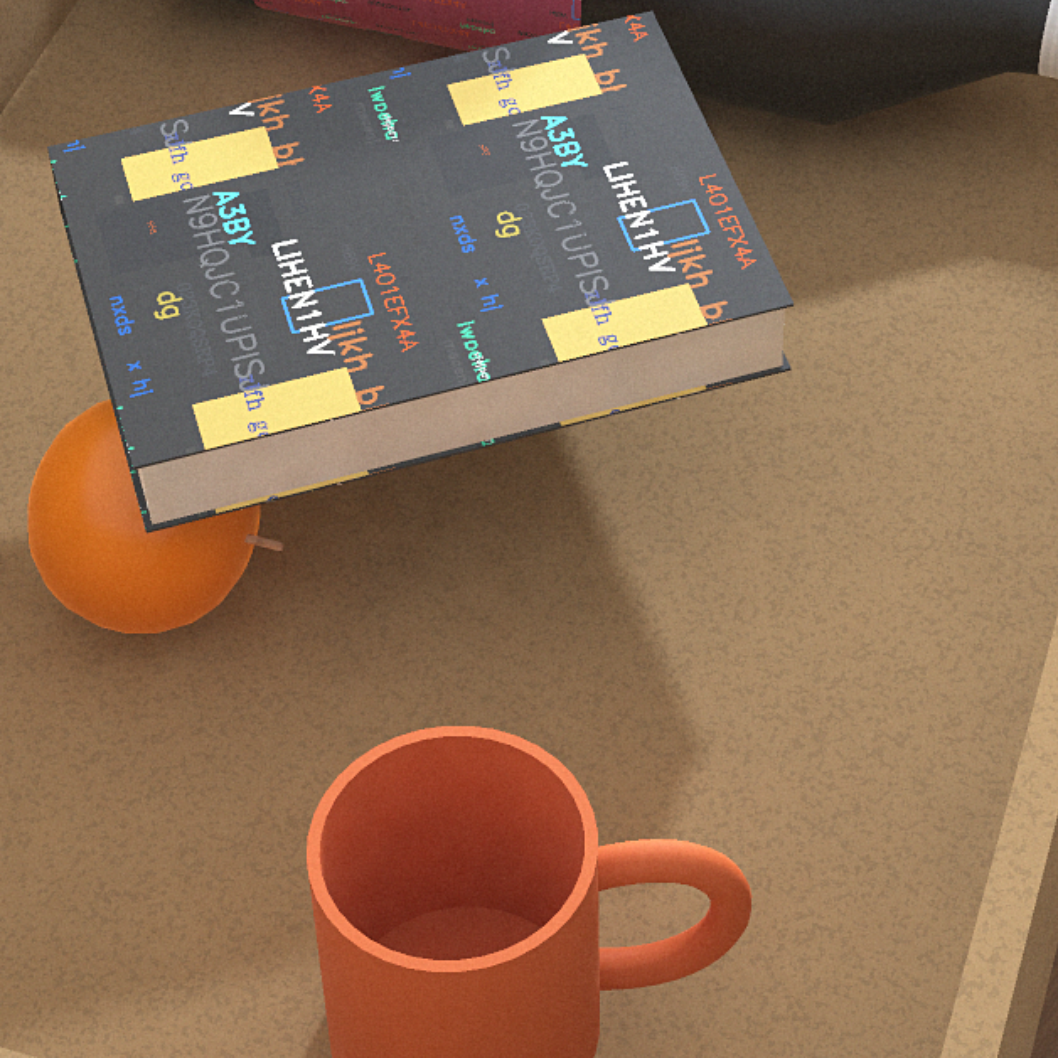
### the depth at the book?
0.813 metres

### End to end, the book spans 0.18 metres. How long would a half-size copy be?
0.09 metres

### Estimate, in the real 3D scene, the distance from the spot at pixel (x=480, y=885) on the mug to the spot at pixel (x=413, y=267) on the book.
0.165 metres

